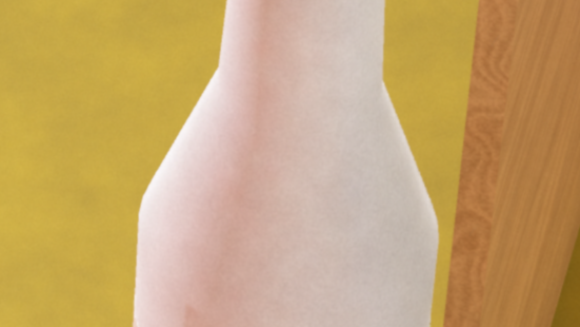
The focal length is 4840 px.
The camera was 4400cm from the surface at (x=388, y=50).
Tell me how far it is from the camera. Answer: It looks closer to 232cm, so I'd double-check that 4400cm.
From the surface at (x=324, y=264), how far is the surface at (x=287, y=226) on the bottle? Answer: 1cm.
